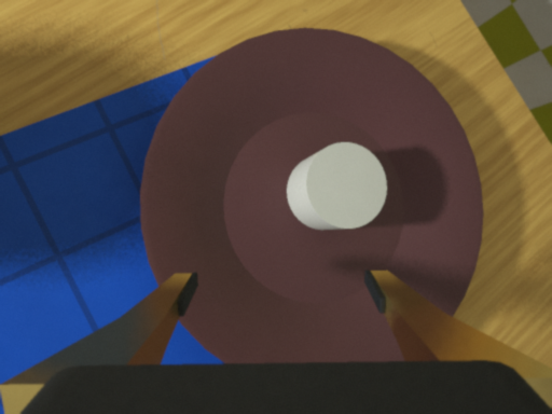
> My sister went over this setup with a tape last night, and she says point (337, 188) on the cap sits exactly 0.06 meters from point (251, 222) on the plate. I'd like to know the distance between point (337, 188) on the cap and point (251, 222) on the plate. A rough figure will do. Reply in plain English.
I'll go with the given 0.06 meters.
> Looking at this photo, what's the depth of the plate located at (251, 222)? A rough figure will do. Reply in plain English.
The camera is 0.26 meters from the plate located at (251, 222).
